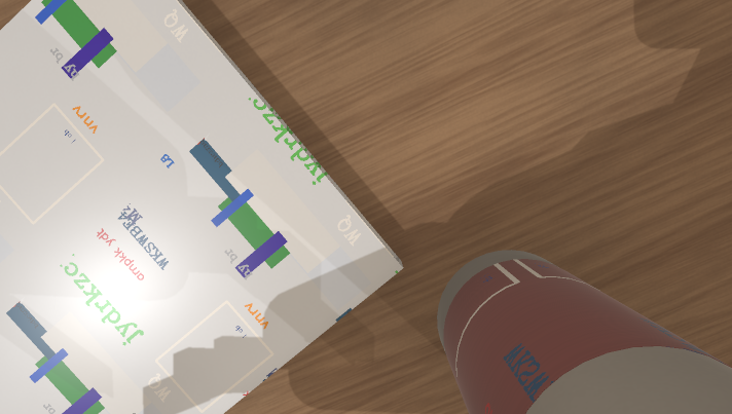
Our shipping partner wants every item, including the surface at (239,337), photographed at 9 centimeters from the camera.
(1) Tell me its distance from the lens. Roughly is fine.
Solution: 16 centimeters
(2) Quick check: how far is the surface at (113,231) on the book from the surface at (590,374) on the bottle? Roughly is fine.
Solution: 13 centimeters
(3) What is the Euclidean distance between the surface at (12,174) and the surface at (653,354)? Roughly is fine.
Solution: 17 centimeters
